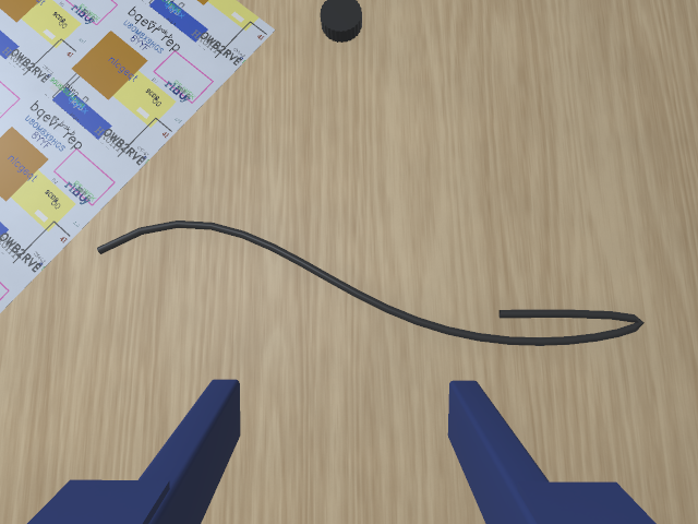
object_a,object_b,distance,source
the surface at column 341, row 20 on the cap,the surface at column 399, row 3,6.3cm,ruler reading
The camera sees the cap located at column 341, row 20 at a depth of 49.9cm.
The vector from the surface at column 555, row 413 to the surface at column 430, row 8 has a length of 37.7cm.
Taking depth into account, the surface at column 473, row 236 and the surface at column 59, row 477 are 38.9cm apart.
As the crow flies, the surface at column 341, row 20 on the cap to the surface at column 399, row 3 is 6.3cm.
